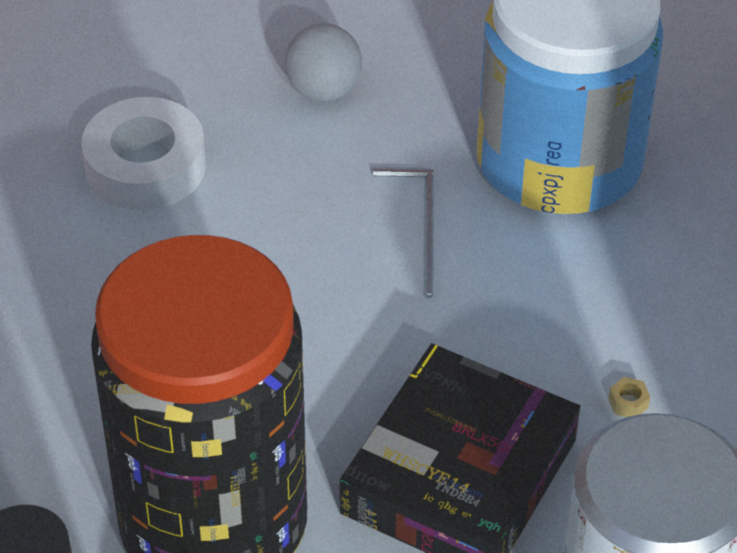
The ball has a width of 3.9 centimetres.
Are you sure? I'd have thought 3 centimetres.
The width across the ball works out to 3.9 centimetres.
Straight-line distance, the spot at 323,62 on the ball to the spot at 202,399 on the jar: 31.2 centimetres.
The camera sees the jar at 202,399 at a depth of 76.1 centimetres.
